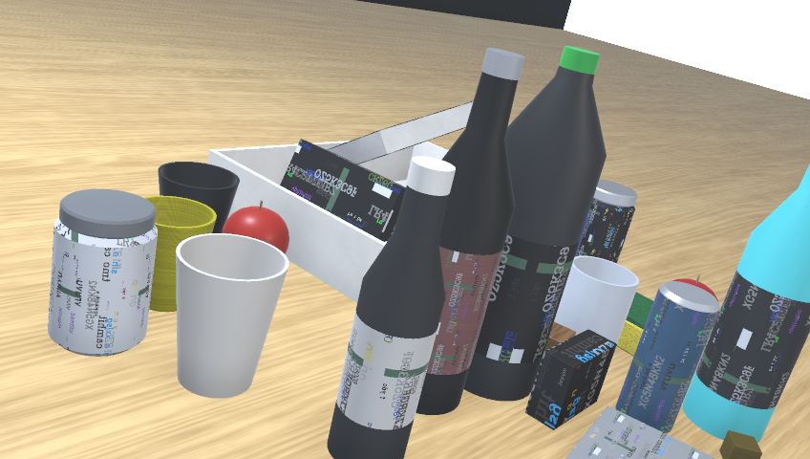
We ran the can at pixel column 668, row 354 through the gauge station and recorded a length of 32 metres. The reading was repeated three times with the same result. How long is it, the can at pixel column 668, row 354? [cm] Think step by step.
32 metres can't be right, so I'll go by the picture.
Distance ≈ 68.6 cm
Edges: (640, 421), (694, 286)
Span in the image = √((694 - 640)² + (421 - 286)²) = 145 px
Focal length ≈ 770 px
Physical span = distance · span in the image / focal length = 68.6 · 145 / 770 = 12.9 cm
